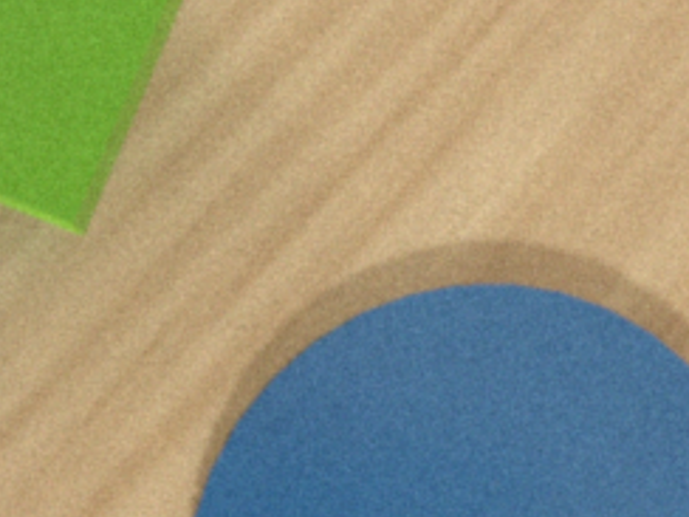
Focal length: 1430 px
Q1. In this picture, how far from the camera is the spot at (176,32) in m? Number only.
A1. 0.23

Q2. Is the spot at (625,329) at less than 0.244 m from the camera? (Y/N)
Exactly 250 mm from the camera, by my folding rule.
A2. N.

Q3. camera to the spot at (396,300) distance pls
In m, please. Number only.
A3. 0.244

